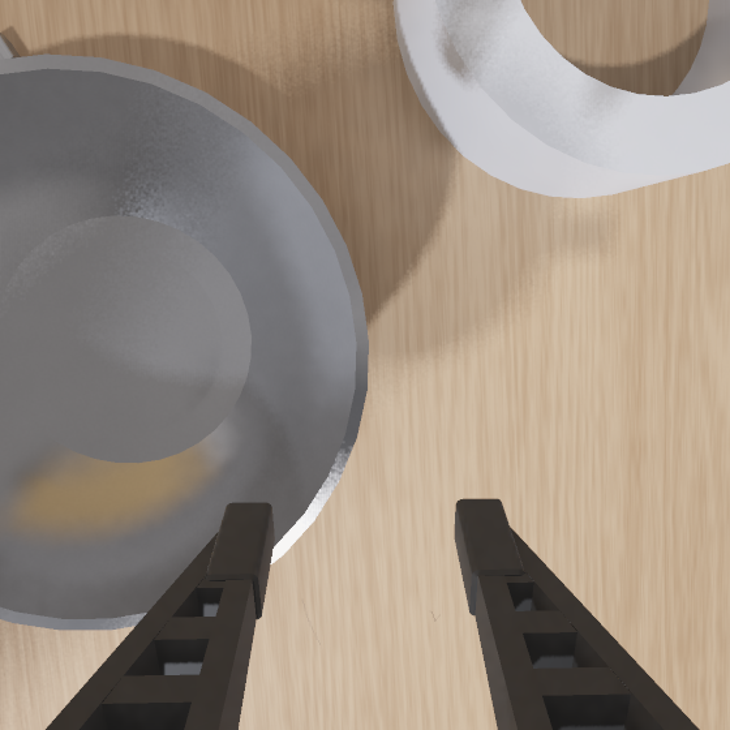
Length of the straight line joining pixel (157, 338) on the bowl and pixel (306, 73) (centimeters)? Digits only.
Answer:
8.7
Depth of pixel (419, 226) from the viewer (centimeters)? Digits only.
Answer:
19.9
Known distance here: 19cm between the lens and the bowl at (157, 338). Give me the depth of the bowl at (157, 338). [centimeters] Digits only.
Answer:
19
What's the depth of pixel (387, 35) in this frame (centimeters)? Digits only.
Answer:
18.7
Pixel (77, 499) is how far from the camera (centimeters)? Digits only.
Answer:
18.6
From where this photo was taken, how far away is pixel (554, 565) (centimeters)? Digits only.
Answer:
21.3
